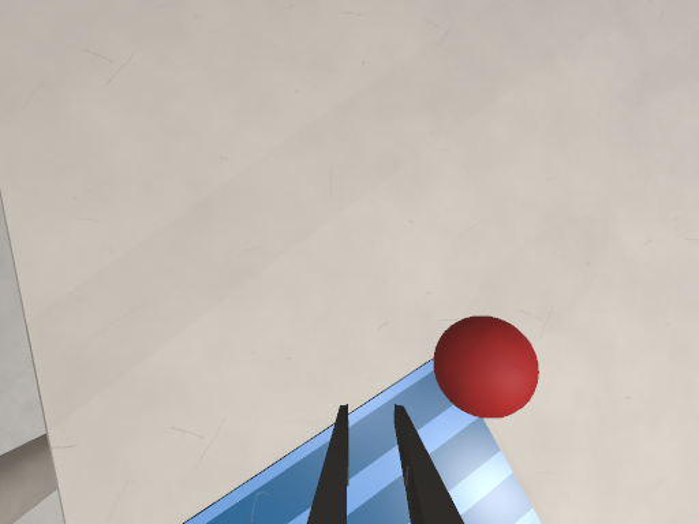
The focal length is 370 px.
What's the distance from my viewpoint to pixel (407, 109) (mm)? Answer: around 314 mm
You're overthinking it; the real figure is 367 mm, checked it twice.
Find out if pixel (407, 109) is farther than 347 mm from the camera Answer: yes
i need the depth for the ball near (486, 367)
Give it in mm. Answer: around 258 mm
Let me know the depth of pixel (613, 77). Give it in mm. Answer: around 433 mm
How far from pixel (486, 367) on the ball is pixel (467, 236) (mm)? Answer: around 141 mm
